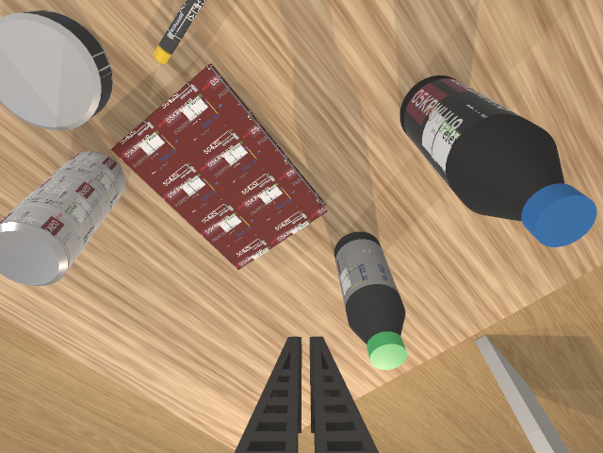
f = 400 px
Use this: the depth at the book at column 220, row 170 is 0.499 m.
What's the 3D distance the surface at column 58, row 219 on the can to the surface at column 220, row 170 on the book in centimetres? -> 18.7 centimetres.
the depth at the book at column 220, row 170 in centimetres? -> 49.9 centimetres.
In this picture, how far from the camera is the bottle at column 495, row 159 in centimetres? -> 30.8 centimetres.
